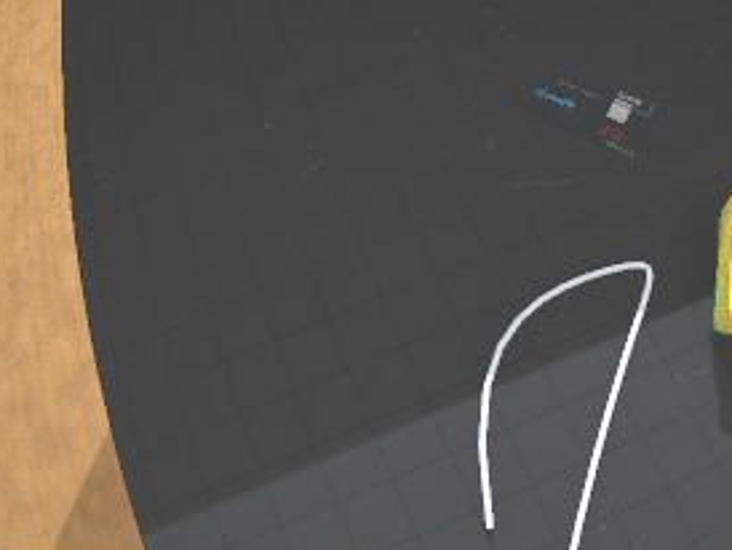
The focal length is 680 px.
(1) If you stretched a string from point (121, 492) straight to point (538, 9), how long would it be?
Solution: 1066 millimetres
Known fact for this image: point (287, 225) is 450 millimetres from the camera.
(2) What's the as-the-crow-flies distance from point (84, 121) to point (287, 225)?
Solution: 219 millimetres
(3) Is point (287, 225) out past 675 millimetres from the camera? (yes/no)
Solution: no
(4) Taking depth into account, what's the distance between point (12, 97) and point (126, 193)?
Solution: 1496 millimetres
